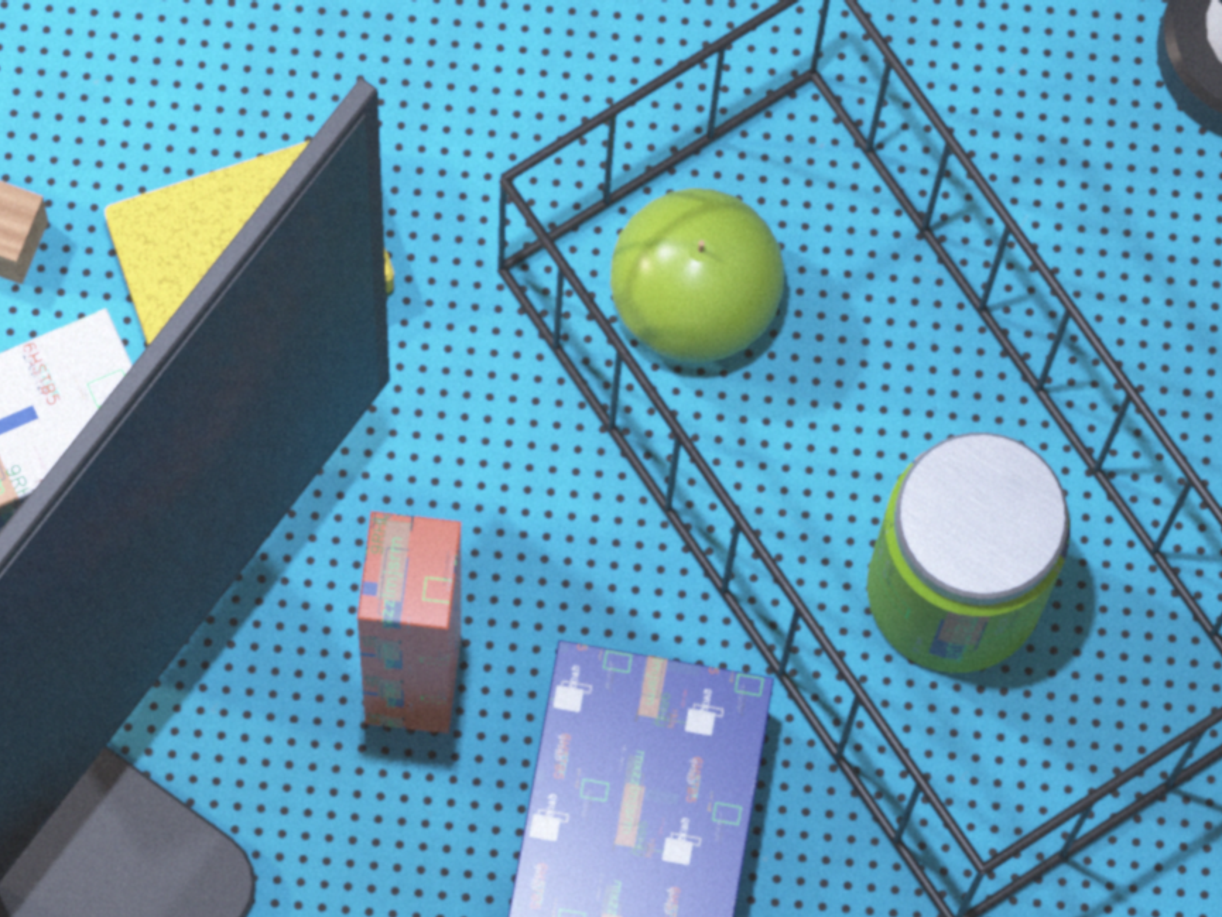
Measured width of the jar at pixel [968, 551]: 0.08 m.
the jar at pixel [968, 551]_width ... 0.08 m
